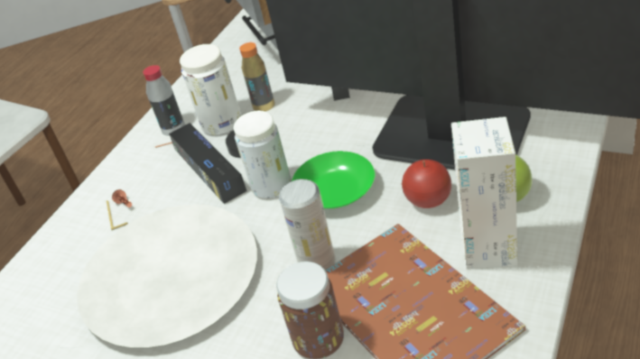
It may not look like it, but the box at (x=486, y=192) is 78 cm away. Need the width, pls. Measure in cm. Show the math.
Distance ≈ 78.0 cm (from the question)
Endpoints: (457, 195), (516, 191)
Span in the image = √((516 - 457)² + (195 - 191)²) = 59 px
Focal length ≈ 730 px
Actual span = distance · span in the image / focal length = 78.0 · 59 / 730 = 6.3 cm
